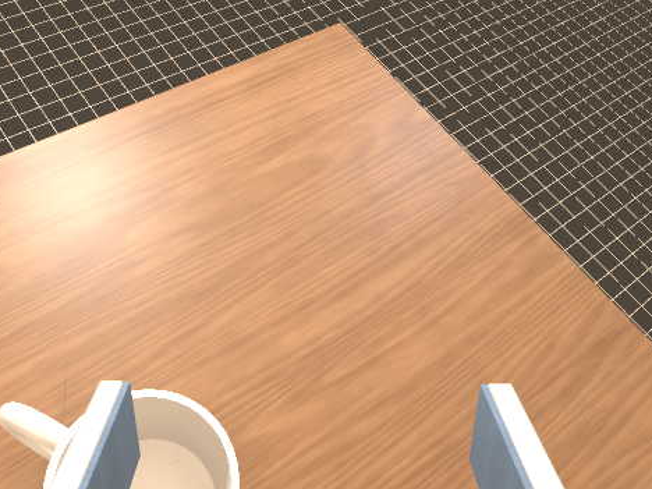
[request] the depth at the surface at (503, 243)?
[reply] It's roughly 415 mm from the lens.
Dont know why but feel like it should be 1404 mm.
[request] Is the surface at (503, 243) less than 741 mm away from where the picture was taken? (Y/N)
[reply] Y
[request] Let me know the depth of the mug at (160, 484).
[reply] Close to 289 mm.
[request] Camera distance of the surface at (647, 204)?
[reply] Its depth is about 1659 mm.
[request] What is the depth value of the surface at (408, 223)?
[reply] About 406 mm.
